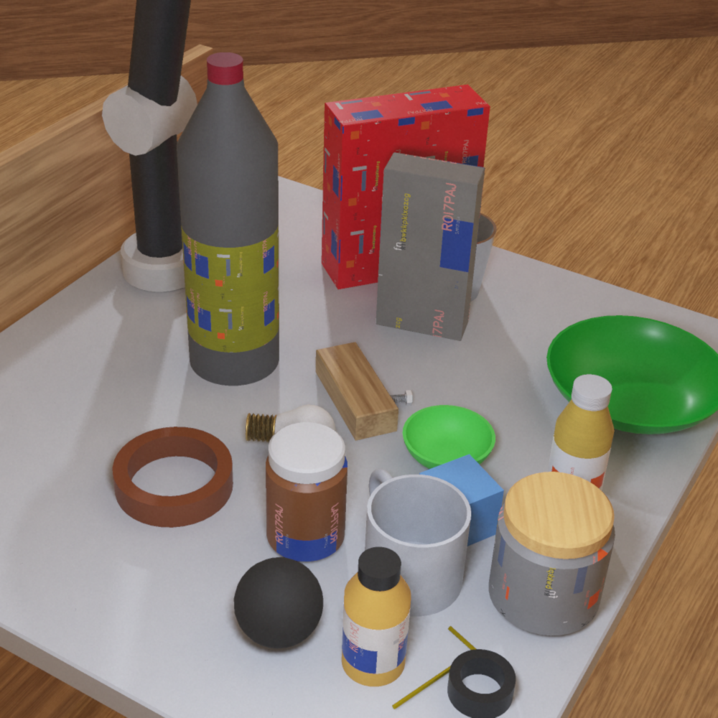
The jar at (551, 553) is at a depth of 88.2 cm.
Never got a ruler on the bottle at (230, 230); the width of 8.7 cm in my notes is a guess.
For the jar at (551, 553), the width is 8.5 cm.
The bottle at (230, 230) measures 8.6 cm across.
